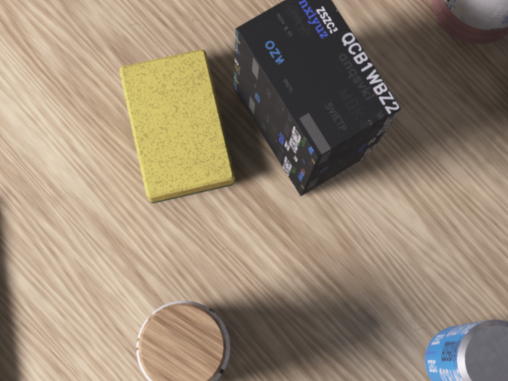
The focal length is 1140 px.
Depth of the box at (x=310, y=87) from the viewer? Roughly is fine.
Around 0.74 m.
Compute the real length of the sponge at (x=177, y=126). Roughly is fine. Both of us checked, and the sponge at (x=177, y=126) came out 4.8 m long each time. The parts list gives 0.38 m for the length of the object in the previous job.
About 0.11 m, going by the photo. Is 4.8 m a typo?
